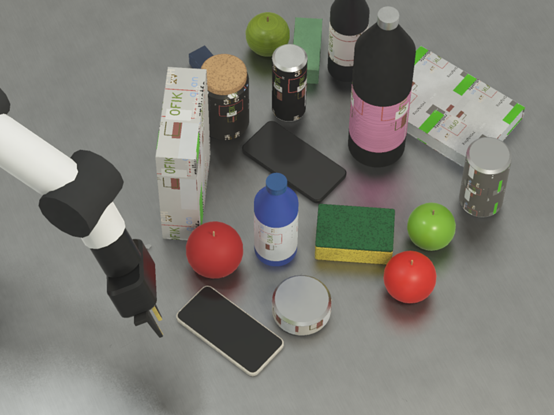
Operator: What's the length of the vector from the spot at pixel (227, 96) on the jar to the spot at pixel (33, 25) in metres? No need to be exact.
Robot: 0.4
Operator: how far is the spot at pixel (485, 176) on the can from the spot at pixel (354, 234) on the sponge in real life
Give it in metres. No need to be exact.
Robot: 0.2
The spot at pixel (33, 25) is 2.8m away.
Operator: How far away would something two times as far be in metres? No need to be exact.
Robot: 5.6
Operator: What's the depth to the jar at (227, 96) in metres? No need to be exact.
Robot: 2.6
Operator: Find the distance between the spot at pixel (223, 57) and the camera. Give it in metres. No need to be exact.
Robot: 2.6
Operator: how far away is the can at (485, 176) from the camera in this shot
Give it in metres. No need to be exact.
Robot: 2.5
